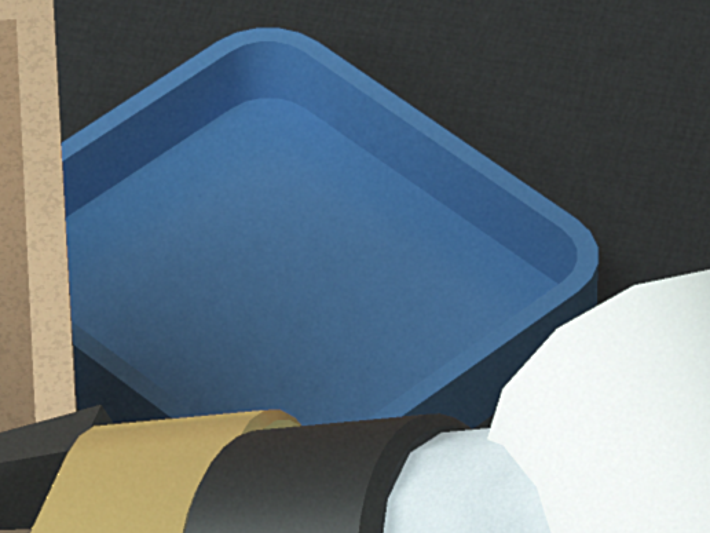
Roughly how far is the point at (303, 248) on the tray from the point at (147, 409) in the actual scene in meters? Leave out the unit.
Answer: 0.11
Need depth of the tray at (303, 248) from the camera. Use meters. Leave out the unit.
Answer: 1.91
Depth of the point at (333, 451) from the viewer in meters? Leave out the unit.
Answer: 1.29
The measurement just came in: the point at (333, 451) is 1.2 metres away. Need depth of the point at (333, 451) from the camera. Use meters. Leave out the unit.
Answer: 1.2
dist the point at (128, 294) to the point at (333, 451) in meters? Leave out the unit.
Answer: 0.57
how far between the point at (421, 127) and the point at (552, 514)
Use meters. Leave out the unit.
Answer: 0.62
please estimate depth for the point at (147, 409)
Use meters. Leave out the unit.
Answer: 1.7
